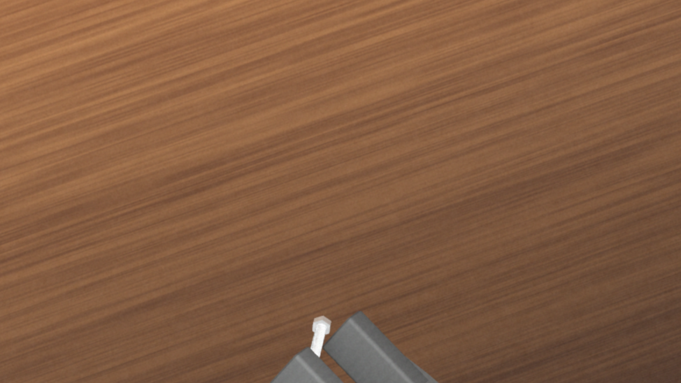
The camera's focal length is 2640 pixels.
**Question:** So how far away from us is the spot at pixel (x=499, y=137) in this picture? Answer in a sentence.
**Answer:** The distance from the camera to the spot at pixel (x=499, y=137) is 0.889 metres.

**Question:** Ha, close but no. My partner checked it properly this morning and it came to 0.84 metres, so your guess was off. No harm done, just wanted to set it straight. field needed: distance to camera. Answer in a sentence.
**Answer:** The z-distance from the camera to the spot at pixel (x=499, y=137) is 0.84 metres.

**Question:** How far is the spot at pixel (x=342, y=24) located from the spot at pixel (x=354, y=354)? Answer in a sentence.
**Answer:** Taking depth into account, the spot at pixel (x=342, y=24) and the spot at pixel (x=354, y=354) are 0.09 metres apart.

